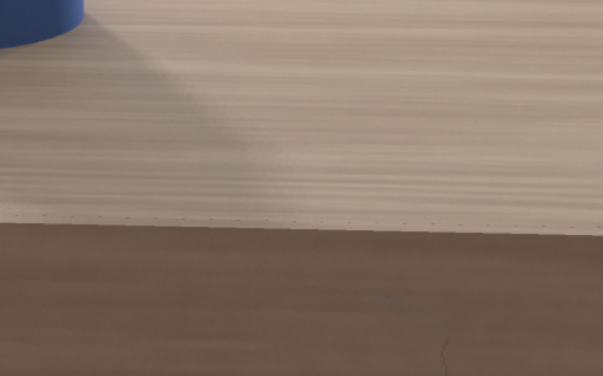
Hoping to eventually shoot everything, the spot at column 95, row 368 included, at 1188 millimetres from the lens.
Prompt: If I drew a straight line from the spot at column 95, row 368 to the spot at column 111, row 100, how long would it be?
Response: 73 millimetres

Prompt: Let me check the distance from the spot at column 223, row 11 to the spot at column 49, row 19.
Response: 33 millimetres

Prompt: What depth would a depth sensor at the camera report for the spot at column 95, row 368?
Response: 863 millimetres

